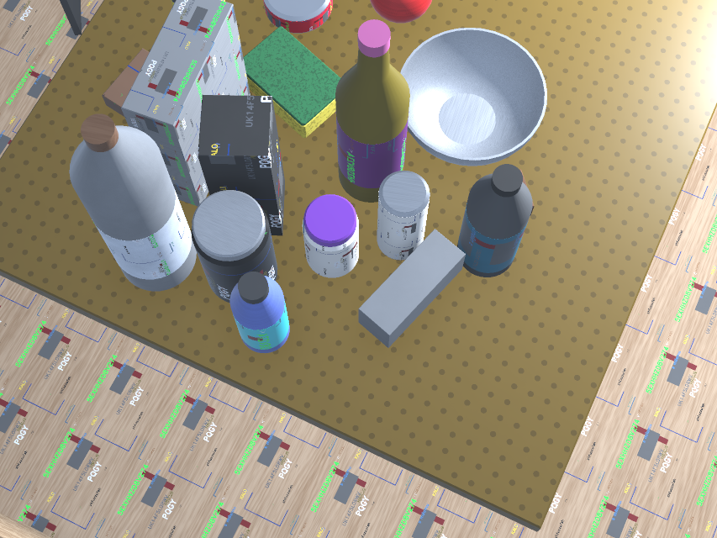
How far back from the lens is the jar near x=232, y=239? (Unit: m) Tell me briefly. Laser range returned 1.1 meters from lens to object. Depth: 1.1 meters.
